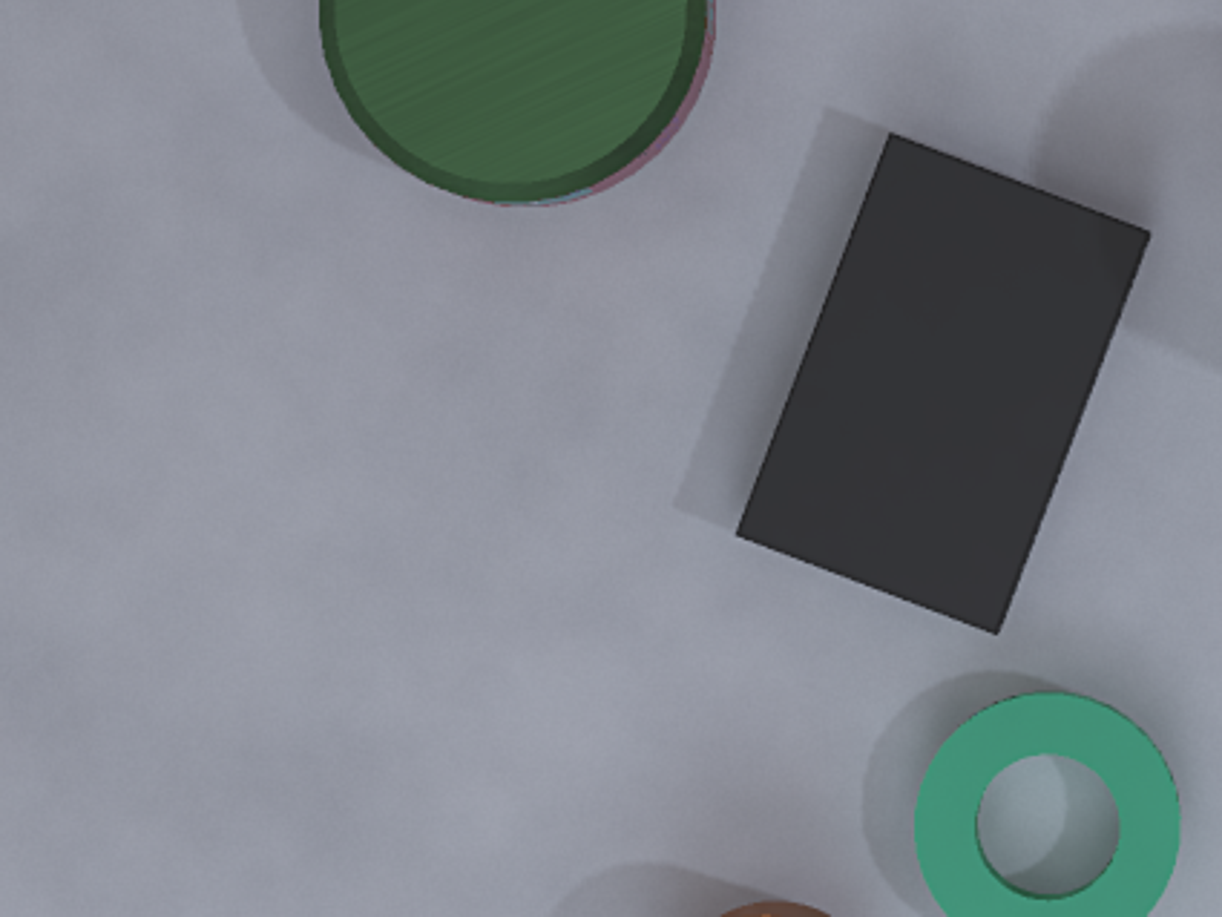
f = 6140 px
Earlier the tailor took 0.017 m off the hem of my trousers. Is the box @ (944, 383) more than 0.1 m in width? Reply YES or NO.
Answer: NO
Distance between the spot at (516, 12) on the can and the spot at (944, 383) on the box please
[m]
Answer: 0.12
